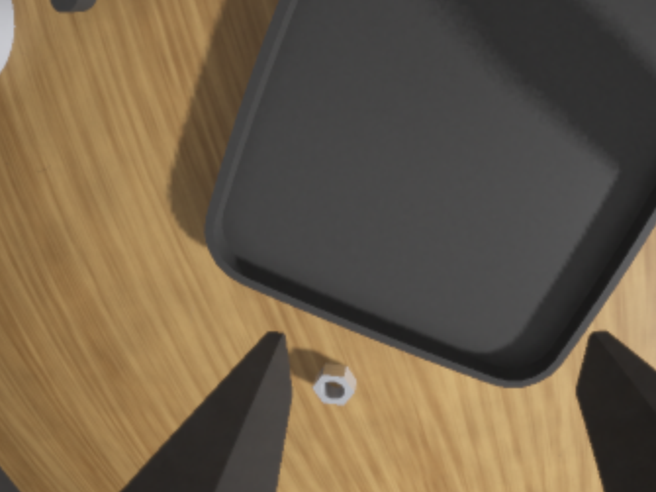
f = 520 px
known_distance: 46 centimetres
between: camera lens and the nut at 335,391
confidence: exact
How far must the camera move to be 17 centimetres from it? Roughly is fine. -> 29 centimetres
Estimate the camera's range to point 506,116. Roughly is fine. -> 34 centimetres
